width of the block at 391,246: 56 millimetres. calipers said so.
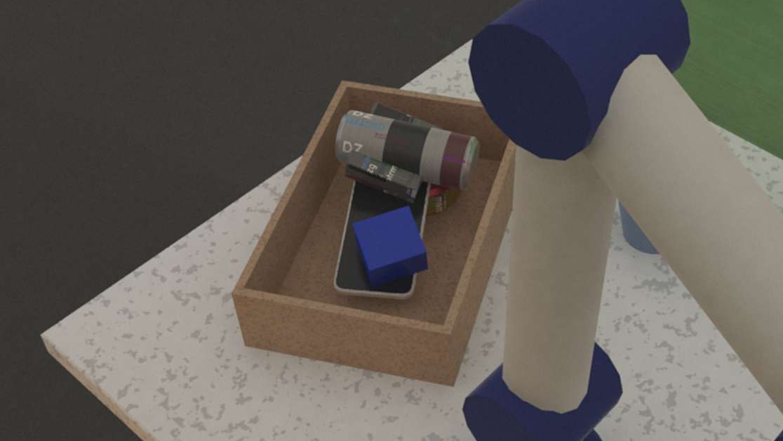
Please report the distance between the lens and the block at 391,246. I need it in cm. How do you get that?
Real span = 5.6 cm (as stated)
Edge pixels: (361, 255), (419, 236)
Apparent span = √((419 − 361)² + (255 − 236)²) = 61 px
Focal length ≈ 1200 px
Depth = focal length × real span ÷ apparent span = 1200 × 5.6 ÷ 61 = 110.2 cm
